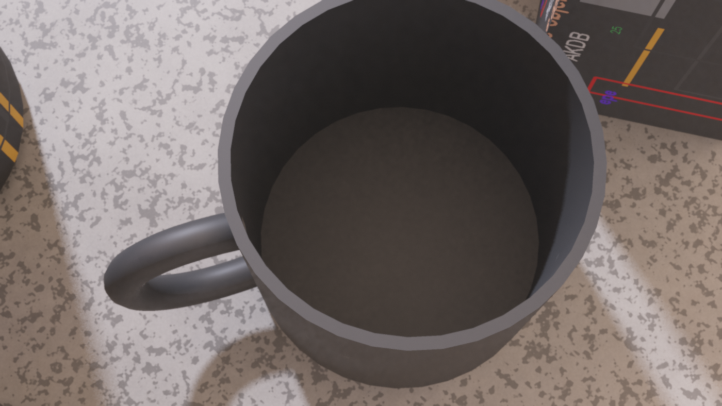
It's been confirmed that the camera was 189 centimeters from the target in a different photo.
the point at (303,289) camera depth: 32 centimeters
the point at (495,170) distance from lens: 33 centimeters
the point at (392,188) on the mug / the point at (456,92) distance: 4 centimeters
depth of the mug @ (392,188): 33 centimeters
